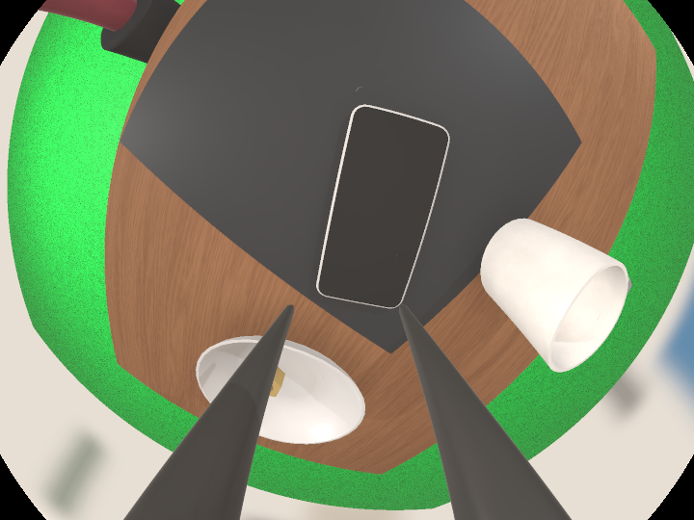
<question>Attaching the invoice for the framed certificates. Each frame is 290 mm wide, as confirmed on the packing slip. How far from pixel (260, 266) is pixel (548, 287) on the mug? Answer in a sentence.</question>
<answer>It's about 219 mm.</answer>
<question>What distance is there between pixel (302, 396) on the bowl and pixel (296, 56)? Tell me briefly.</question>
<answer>Roughly 345 mm.</answer>
